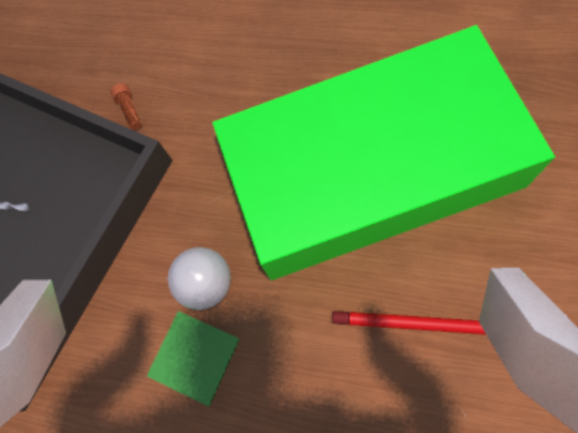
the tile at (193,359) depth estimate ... 34.3 cm
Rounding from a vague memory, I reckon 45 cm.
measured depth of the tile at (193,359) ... 34.3 cm
